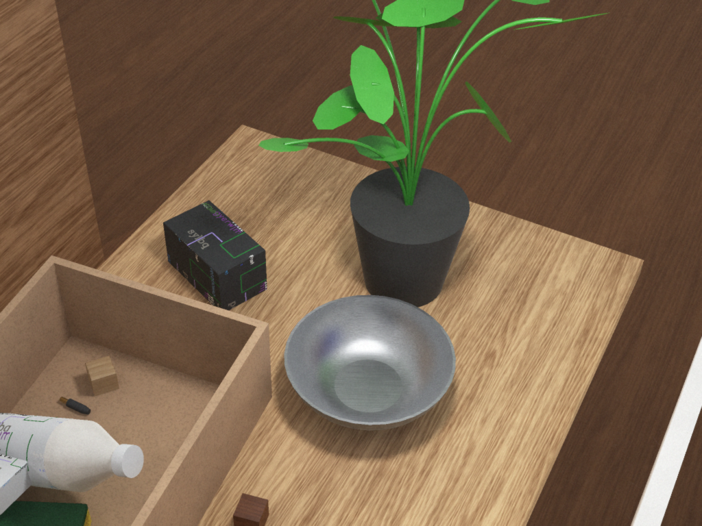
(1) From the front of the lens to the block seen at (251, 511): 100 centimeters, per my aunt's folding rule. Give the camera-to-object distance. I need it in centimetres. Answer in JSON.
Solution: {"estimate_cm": 100}
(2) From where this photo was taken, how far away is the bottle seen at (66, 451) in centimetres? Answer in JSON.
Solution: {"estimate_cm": 94.6}
